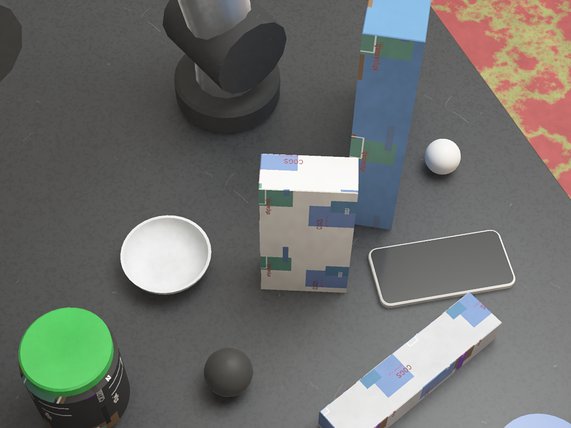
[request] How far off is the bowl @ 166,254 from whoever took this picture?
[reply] about 1.059 m
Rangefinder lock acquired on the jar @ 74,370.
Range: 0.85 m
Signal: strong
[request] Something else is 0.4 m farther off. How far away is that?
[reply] 1.25 m
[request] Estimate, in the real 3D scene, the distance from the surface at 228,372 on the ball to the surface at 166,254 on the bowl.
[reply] about 0.17 m
